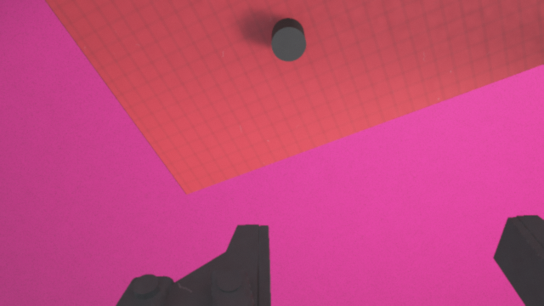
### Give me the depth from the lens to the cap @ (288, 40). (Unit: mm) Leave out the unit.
330

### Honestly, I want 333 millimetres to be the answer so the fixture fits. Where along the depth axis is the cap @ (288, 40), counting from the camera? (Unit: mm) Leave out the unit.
330

